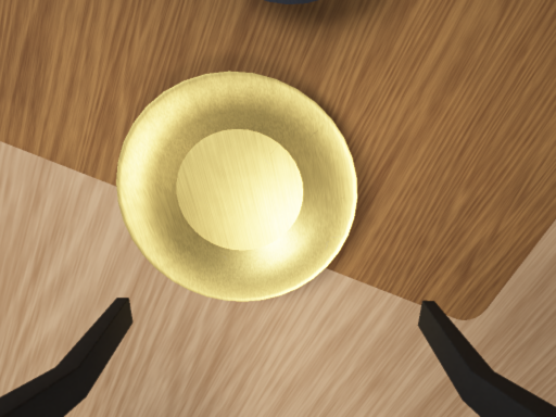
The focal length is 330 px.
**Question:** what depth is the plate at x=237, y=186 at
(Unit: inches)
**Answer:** 9.3 in

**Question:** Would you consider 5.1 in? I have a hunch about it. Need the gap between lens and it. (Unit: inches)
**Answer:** 9.3 in

